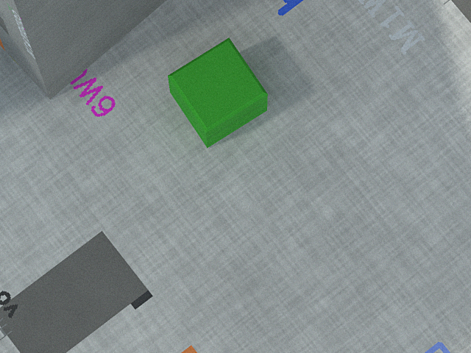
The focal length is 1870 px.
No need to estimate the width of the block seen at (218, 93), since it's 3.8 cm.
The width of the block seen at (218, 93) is 3.8 cm.
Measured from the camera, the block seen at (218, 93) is 84.1 cm away.
